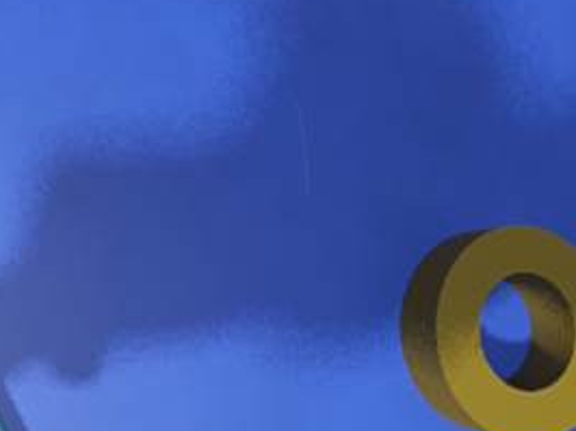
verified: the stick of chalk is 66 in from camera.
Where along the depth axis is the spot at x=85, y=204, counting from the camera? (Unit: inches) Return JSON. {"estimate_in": 7.4}
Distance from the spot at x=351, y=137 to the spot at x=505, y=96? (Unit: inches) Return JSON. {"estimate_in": 2.2}
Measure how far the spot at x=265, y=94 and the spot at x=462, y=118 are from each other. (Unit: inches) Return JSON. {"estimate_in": 2.5}
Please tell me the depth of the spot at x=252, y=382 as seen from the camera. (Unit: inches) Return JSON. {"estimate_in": 7.8}
